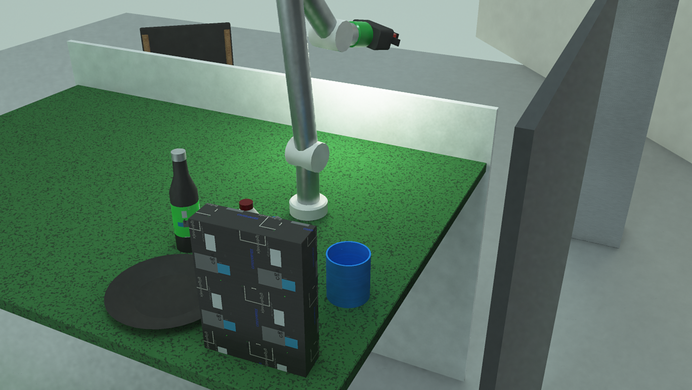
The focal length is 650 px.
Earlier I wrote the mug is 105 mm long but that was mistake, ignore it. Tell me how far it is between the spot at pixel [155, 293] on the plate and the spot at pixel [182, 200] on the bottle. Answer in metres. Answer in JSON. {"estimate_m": 0.202}
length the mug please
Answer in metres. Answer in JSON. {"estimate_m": 0.132}
